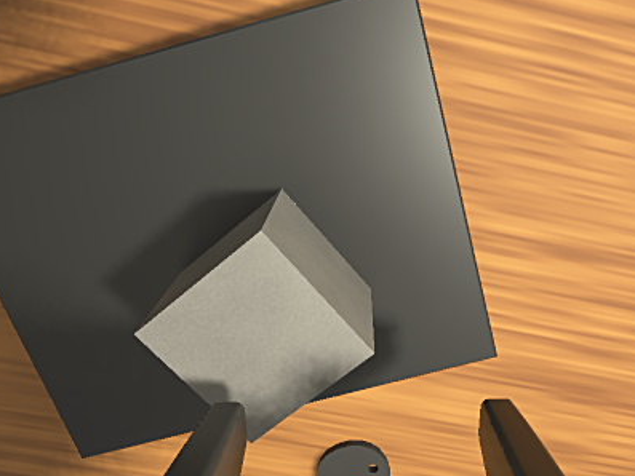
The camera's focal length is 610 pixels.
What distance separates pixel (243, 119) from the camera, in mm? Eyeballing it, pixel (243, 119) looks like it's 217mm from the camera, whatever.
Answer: 170mm
